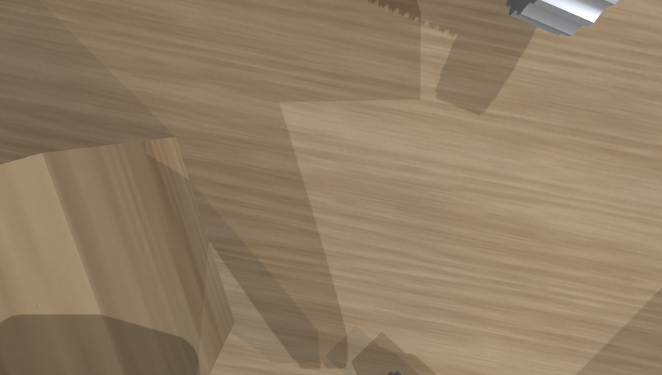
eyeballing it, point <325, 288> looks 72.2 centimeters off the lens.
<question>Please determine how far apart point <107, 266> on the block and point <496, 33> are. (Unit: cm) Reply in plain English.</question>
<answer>A string stretched from point <107, 266> on the block to point <496, 33> would measure 9.7 centimeters.</answer>
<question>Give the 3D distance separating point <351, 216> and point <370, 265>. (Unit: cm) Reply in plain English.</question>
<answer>A string stretched from point <351, 216> to point <370, 265> would measure 1.4 centimeters.</answer>
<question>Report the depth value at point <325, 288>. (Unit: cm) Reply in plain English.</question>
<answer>Along the camera's viewing axis, point <325, 288> is 11.7 centimeters out.</answer>
